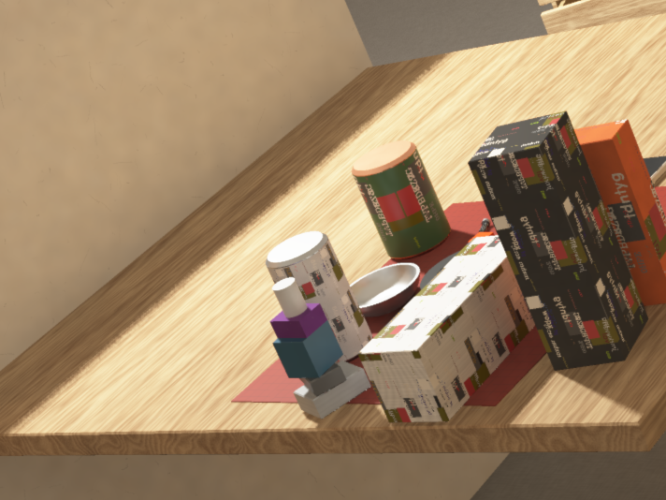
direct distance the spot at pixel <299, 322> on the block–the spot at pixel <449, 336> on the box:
0.15 m
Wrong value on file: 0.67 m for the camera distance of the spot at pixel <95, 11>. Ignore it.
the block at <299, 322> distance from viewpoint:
1.78 m
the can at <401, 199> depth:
2.05 m
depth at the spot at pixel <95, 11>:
2.45 m
